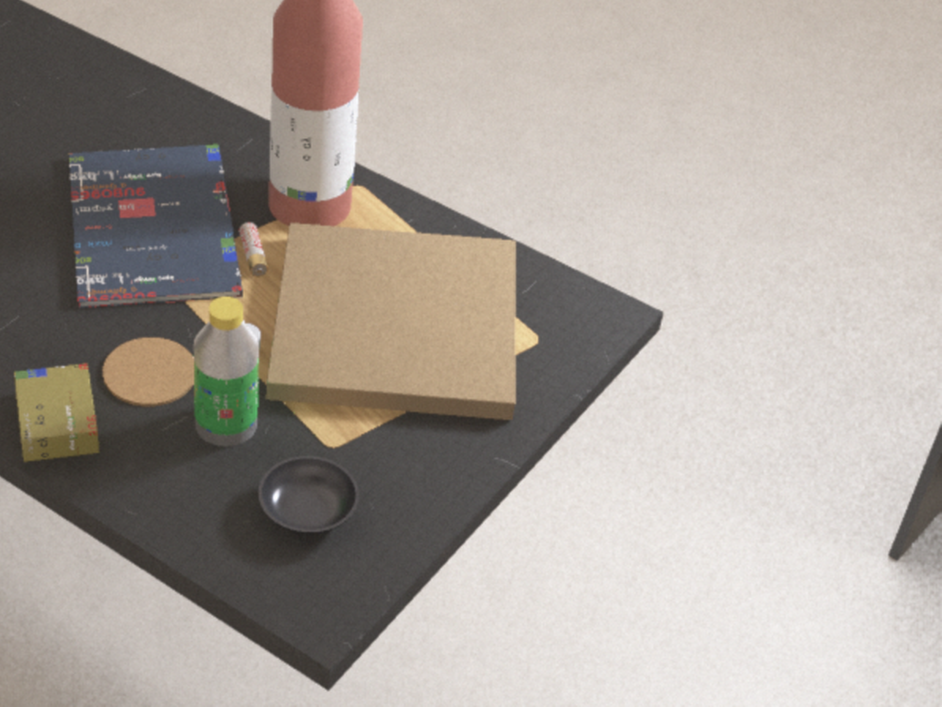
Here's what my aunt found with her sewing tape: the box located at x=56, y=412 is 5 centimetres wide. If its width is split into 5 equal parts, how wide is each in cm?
1
